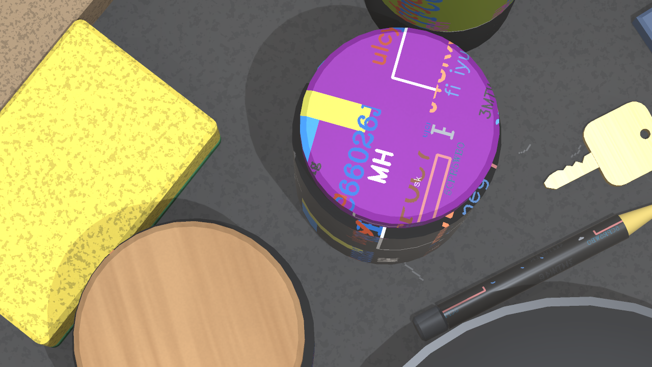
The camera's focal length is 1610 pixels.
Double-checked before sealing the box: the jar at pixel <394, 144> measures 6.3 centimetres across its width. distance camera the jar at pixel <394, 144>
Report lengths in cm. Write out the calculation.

Actual size ≈ 6.3 cm (your figure)
Edge pixels: (292, 146), (500, 146)
Apparent size = 500 - 292 = 208 px
Depth = focal length × actual size / apparent size = 1610 × 6.3 / 208 = 48.8 cm
